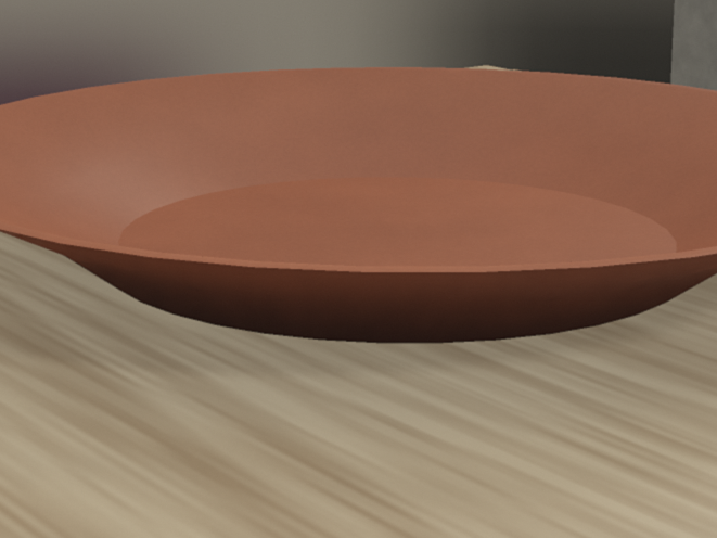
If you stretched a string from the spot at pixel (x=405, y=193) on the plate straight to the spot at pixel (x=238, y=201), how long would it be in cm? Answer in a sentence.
I'd say 3.4 centimetres.
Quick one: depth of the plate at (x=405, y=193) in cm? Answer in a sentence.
The plate at (x=405, y=193) sits about 37.9 centimetres away.
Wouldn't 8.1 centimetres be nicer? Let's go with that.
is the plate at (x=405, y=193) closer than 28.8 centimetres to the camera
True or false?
false
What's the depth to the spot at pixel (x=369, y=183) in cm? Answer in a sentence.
I'd estimate 38.8 centimetres.
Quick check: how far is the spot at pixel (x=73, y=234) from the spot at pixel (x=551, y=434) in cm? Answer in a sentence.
It comes to 11.1 centimetres.
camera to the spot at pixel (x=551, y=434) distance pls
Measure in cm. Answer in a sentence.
The spot at pixel (x=551, y=434) sits about 25.5 centimetres away.
